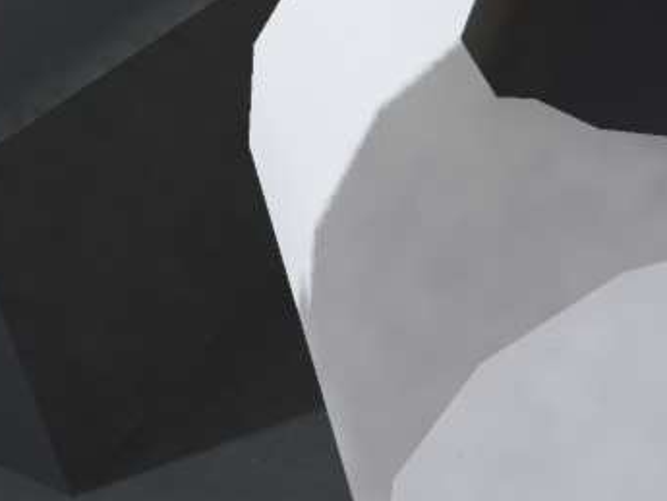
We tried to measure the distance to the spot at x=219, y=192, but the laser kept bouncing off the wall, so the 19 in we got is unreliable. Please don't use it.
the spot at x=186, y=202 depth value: 22 in
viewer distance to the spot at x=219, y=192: 22 in
